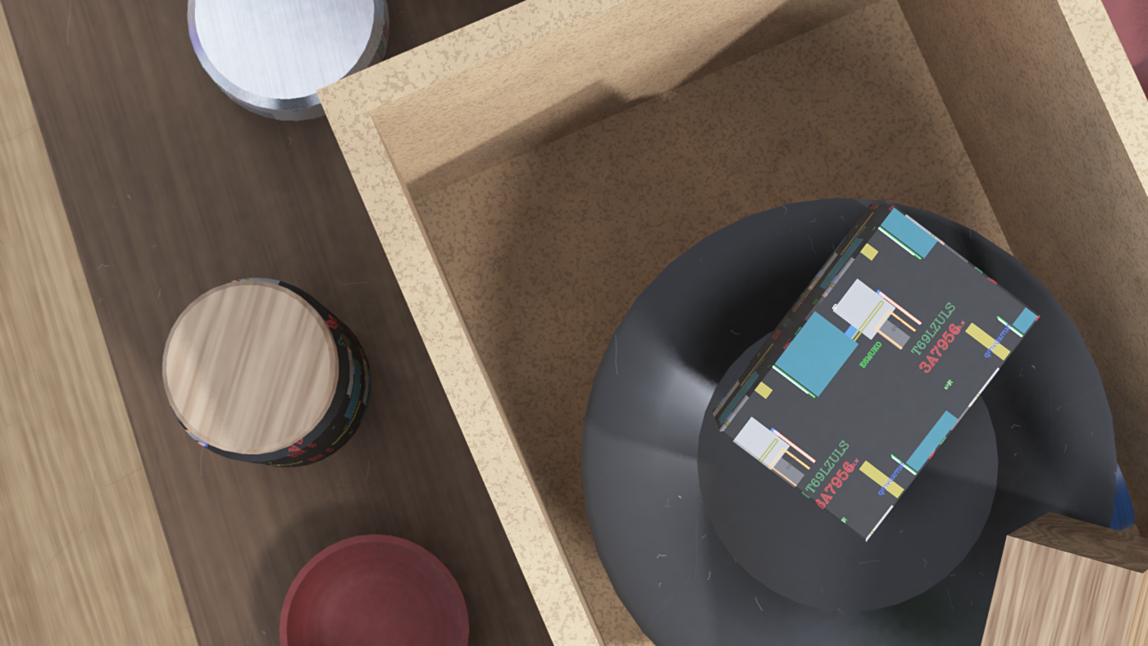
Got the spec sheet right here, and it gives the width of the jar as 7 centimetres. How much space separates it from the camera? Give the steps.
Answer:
Actual size ≈ 7.0 cm (from the question)
Endpoints: (250, 461), (284, 282)
Apparent size = √((284 - 250)² + (461 - 282)²) = 182 px
Focal length ≈ 2190 px
Distance from the camera = focal length · actual size / apparent size = 2190 · 7.0 / 182 = 84.2 cm
